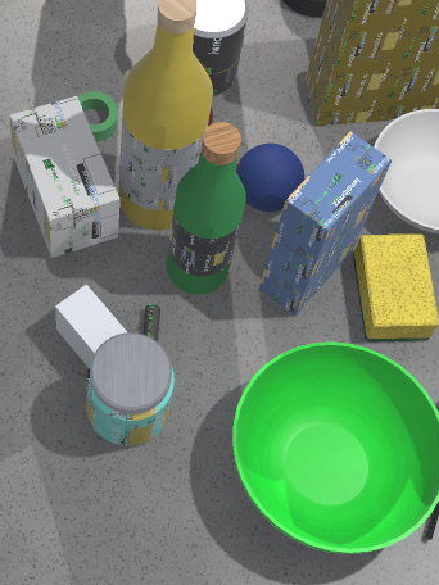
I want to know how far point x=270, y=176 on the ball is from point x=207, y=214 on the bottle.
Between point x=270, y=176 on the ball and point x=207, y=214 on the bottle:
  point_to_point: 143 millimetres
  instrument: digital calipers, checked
It's 143 millimetres.
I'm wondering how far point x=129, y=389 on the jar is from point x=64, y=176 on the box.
I get 219 millimetres.
